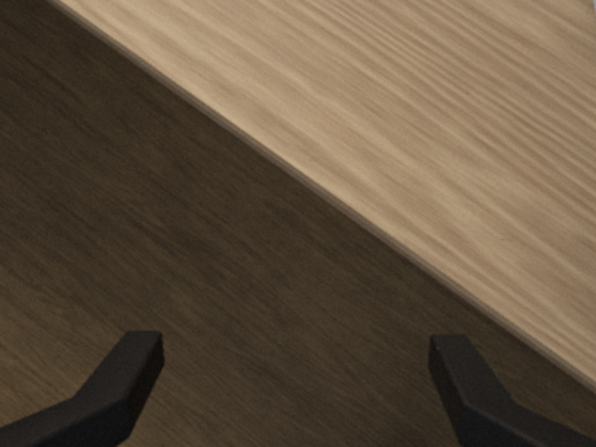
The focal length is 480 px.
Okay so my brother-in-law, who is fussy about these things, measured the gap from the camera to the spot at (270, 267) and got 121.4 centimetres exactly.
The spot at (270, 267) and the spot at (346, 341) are 26.1 centimetres apart.
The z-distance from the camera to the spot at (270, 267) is 121.4 centimetres.
